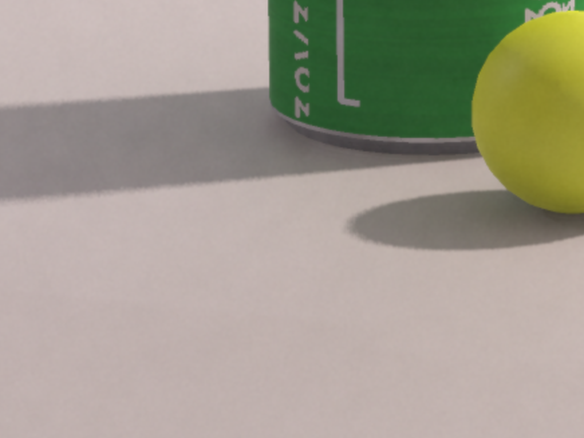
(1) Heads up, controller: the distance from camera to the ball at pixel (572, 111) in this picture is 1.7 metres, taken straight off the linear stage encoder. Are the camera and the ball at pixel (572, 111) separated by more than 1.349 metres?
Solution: Yes.
